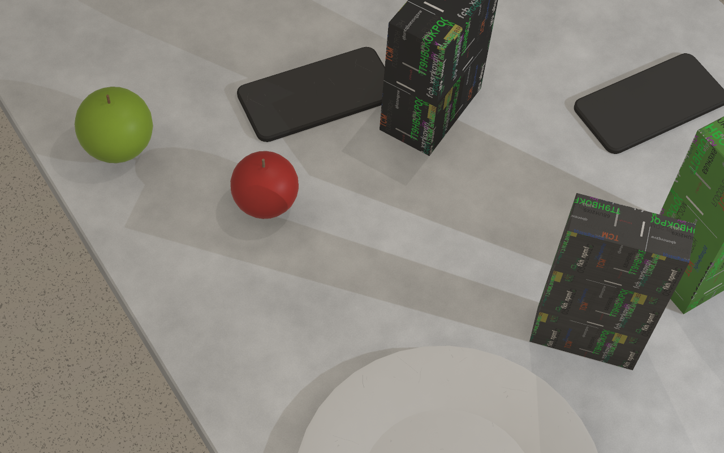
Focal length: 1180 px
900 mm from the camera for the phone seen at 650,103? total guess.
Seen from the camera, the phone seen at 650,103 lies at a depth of 1188 mm.
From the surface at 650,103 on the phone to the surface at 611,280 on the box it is 323 mm.
